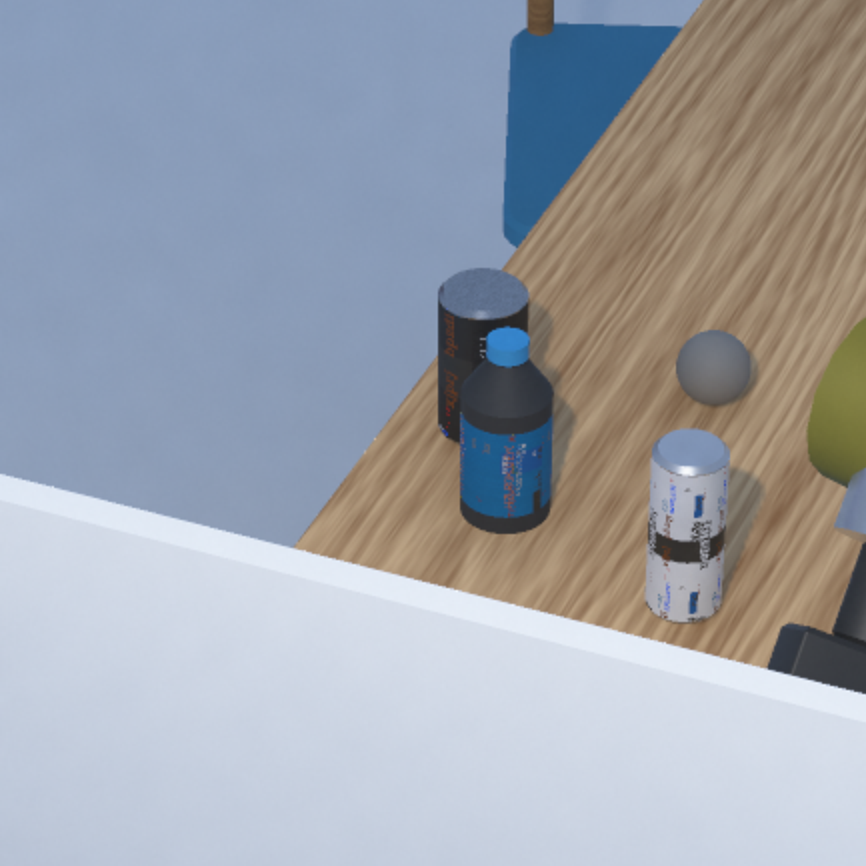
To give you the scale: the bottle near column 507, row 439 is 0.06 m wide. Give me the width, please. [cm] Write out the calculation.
Physical size ≈ 6.0 cm (as stated)
So the width is 6.0 cm.
